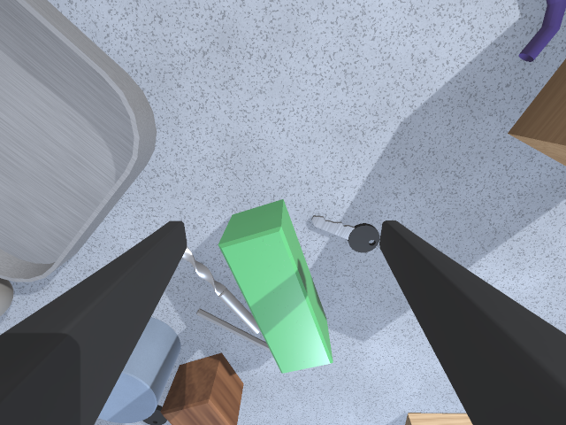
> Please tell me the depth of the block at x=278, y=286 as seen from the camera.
Depth: 5.4 in.
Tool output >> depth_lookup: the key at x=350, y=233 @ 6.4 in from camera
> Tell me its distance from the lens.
That's 6.4 in.
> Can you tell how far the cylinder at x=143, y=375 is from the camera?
It's 6.5 in away.
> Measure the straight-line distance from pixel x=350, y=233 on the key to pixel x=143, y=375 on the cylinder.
5.8 in
